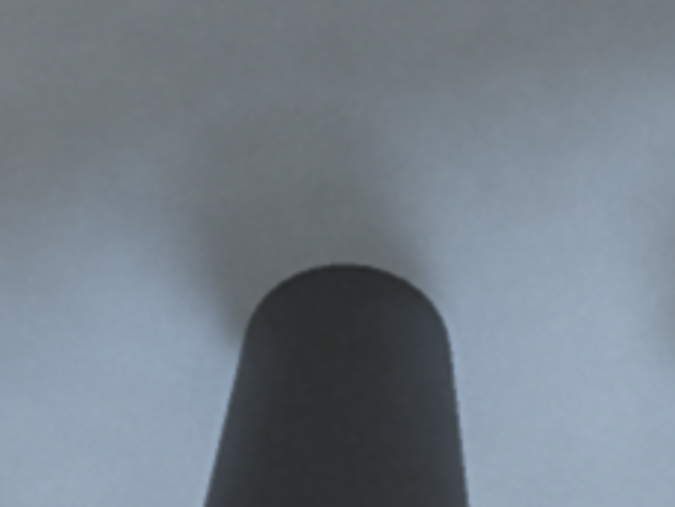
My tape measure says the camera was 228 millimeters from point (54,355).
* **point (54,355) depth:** 228 millimeters.
